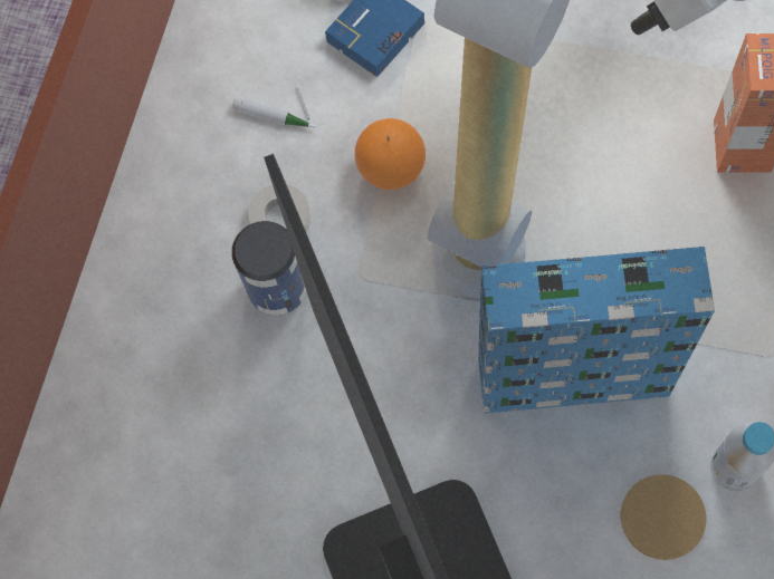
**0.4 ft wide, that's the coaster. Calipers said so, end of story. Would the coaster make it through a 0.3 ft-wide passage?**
Nope

